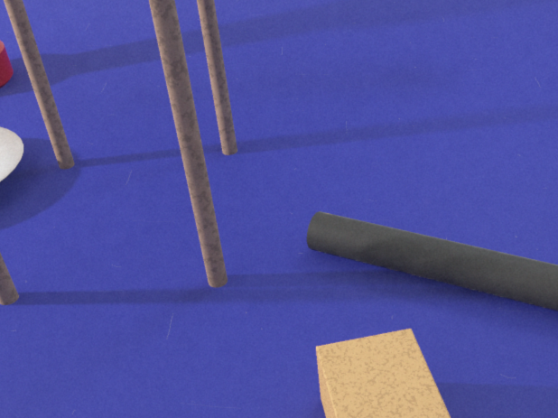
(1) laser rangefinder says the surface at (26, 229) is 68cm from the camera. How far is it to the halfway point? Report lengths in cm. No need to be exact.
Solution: 34cm
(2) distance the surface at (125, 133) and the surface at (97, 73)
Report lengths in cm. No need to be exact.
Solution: Approximately 19cm
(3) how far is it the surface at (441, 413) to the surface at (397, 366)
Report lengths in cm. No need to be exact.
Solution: Approximately 4cm
